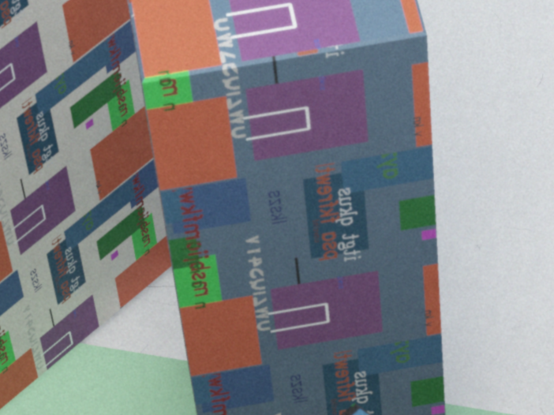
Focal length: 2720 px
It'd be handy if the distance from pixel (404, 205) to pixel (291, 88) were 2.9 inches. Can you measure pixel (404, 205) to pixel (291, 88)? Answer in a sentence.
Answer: The distance is about 2.2 inches.
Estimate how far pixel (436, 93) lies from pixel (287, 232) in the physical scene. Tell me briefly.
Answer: About 8.5 inches apart.
